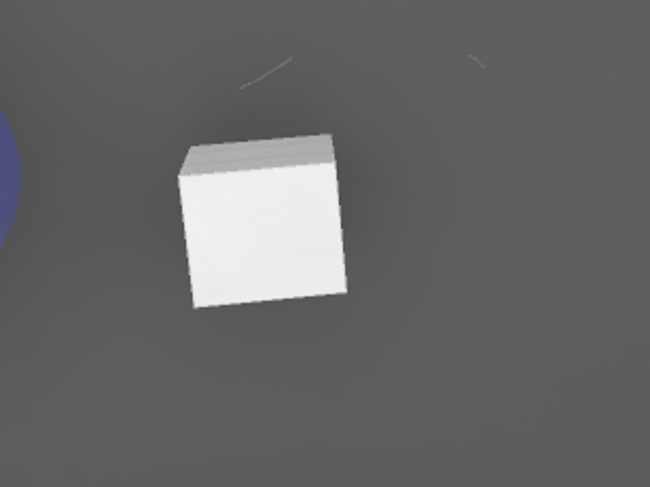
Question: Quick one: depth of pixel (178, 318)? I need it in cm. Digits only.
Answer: 30.1

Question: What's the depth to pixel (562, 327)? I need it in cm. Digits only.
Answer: 30.4

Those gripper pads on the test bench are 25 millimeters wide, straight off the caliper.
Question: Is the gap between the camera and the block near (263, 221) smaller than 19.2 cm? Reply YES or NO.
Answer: NO.

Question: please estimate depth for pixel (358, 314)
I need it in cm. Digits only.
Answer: 30.2

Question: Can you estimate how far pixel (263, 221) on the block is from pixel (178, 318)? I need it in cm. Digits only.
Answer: 5.2

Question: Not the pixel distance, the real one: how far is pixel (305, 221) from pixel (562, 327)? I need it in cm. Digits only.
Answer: 8.2

